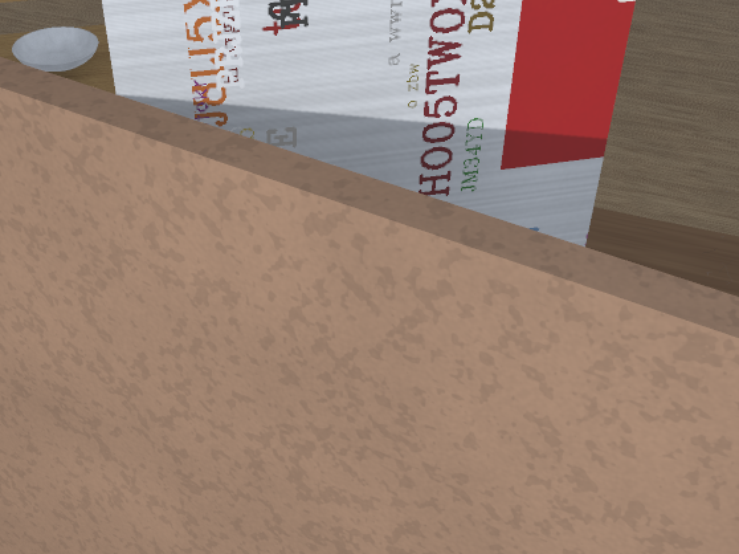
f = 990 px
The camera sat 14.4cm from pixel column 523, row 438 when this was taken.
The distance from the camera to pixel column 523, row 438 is 14.4cm.
